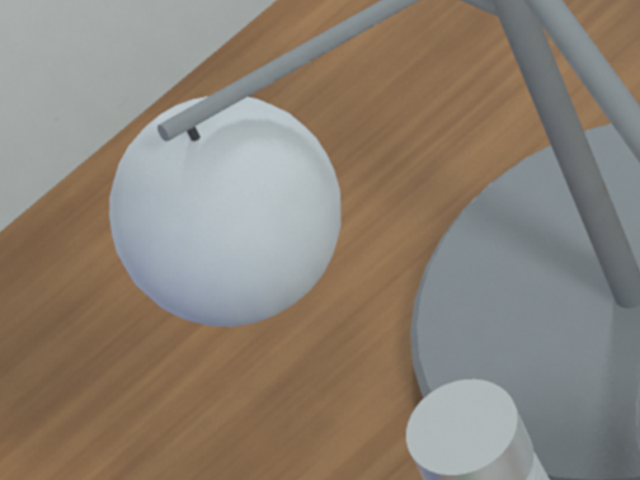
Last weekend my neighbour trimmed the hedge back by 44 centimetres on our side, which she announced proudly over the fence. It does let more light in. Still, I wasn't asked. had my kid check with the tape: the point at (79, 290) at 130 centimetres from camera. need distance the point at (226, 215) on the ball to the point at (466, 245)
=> 18 centimetres
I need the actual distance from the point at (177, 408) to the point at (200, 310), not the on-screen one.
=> 17 centimetres
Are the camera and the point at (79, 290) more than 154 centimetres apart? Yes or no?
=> no
